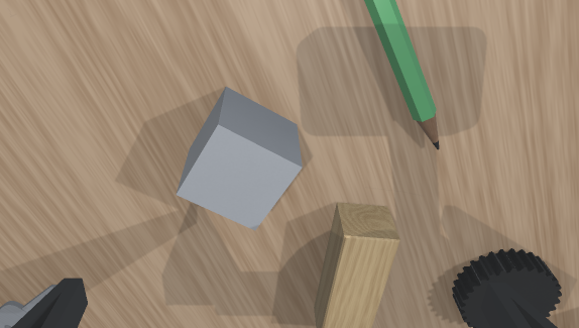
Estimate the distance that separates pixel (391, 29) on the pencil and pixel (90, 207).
16 centimeters
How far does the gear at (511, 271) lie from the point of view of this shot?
23.1 centimeters
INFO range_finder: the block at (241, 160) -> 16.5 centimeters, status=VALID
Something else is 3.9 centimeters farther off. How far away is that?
20.4 centimeters
